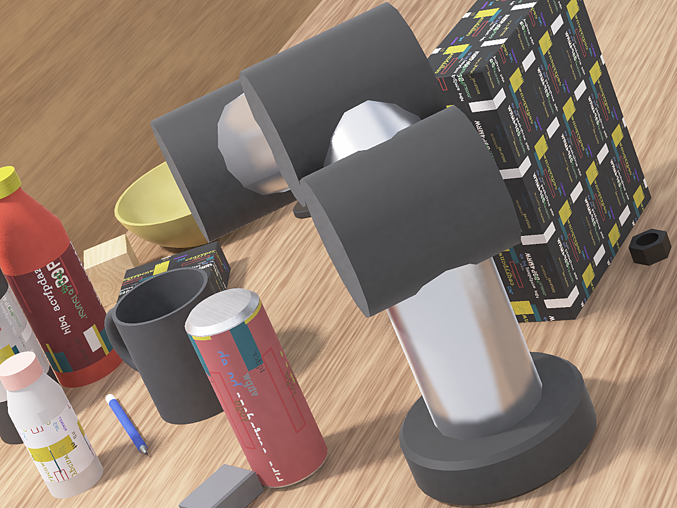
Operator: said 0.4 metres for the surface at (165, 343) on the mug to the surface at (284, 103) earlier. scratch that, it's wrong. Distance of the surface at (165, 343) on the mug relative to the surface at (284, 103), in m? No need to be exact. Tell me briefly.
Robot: Just about 0.3 metres.
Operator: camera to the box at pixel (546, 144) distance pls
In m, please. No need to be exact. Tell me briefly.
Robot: The camera is 1.4 metres from the box at pixel (546, 144).
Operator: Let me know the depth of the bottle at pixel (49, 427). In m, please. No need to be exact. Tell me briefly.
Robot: That's 1.4 metres.
